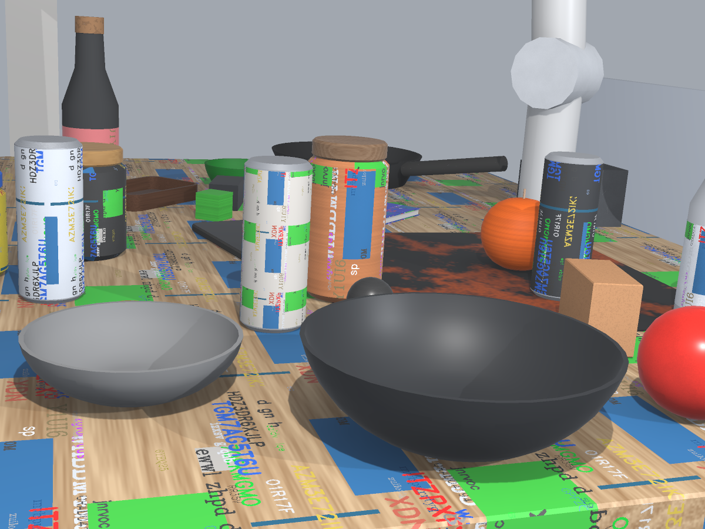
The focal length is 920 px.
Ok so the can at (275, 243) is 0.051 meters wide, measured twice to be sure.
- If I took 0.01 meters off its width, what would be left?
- 0.041 meters.
